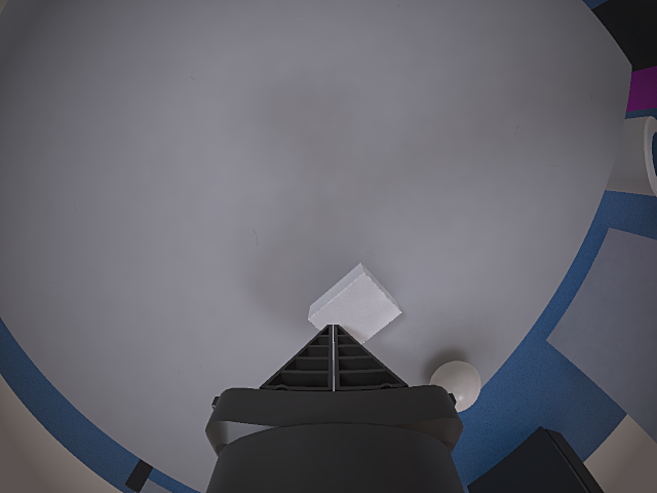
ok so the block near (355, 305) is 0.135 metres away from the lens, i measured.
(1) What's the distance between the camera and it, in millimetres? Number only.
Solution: 135
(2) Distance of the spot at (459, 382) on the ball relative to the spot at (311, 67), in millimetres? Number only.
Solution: 199
